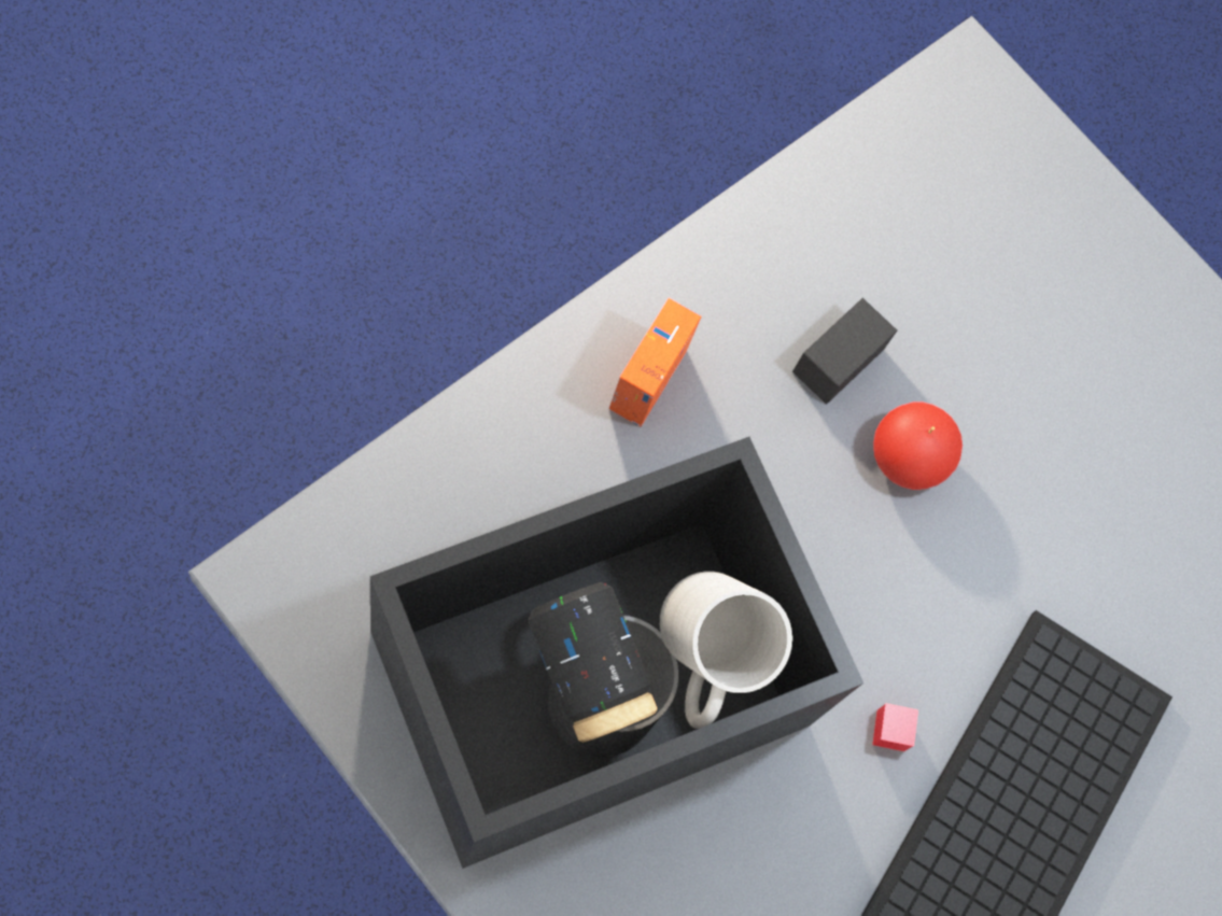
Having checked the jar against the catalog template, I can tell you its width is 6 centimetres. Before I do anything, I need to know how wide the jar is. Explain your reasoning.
Actual span ≈ 6.0 cm (as stated)
There's nothing to calculate: the width is 6.0 cm.
